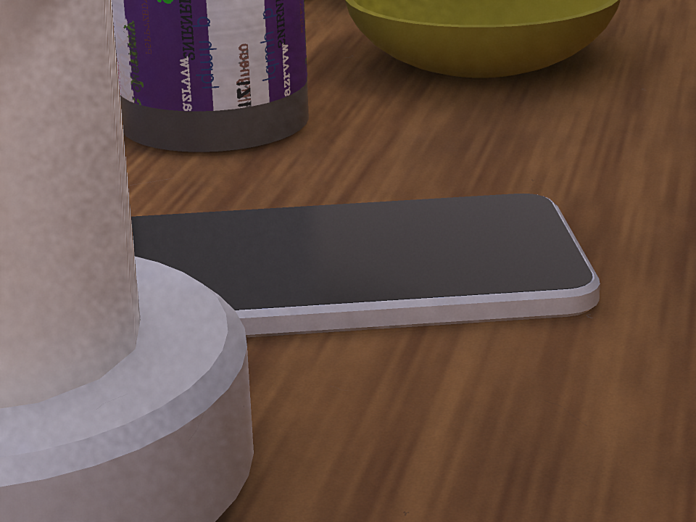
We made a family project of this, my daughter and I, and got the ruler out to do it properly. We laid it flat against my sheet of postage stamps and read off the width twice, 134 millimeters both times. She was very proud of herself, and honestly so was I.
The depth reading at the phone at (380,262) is 445 millimeters.
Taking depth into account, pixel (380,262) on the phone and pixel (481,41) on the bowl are 175 millimeters apart.
